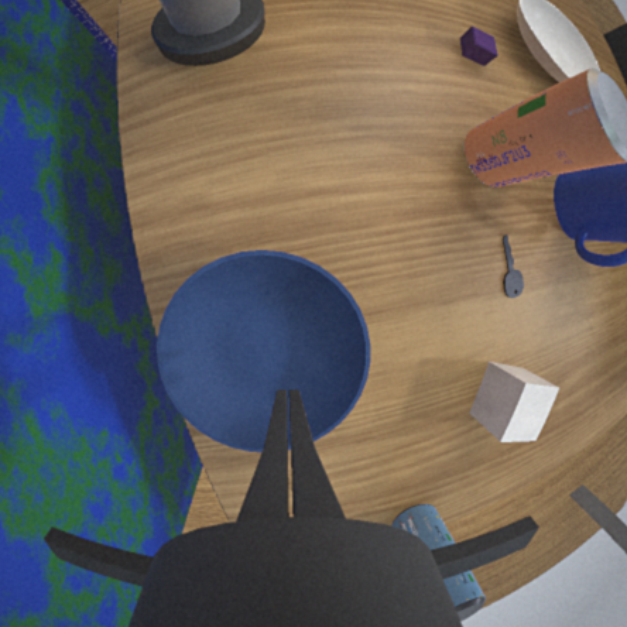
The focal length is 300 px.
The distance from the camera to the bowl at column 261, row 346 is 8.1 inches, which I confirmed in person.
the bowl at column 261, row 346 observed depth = 8.1 inches.
